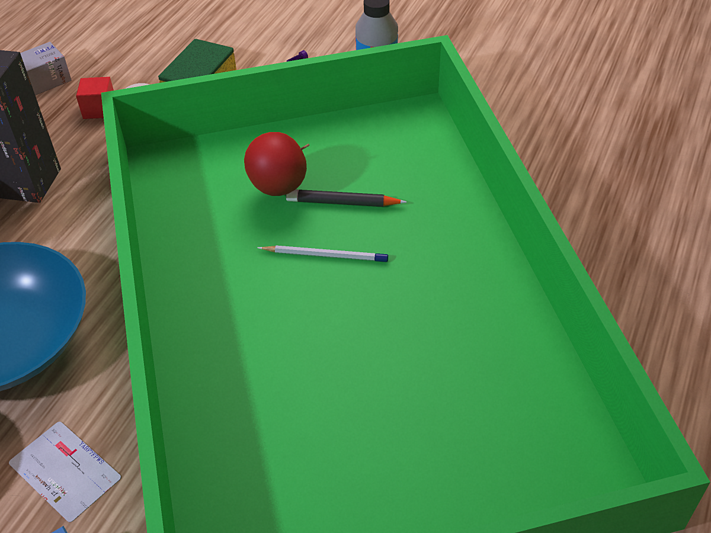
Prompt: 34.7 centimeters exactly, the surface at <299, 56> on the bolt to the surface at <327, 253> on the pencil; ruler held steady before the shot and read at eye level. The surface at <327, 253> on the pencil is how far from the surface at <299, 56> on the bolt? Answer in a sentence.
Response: It comes to 34.7 centimeters.

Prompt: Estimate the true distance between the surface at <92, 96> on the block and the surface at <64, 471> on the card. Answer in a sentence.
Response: I get 48 centimeters.

